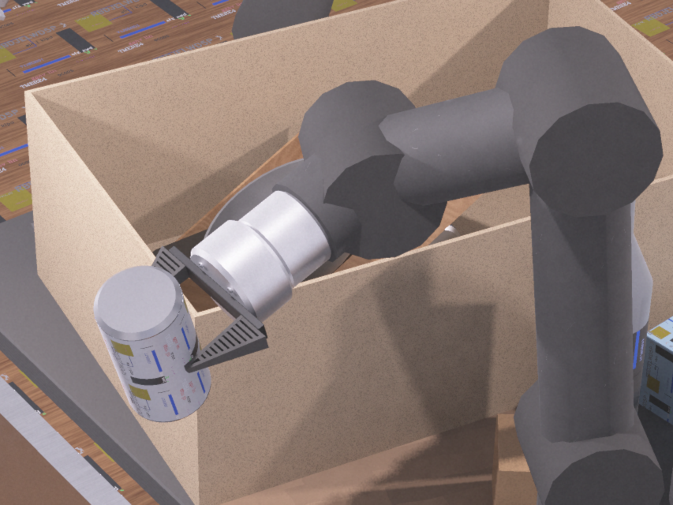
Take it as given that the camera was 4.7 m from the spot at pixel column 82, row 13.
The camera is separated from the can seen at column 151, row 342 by 1.7 m.
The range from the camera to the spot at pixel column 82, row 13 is 4.7 m.
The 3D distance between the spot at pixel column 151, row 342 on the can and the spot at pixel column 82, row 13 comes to 3.1 m.
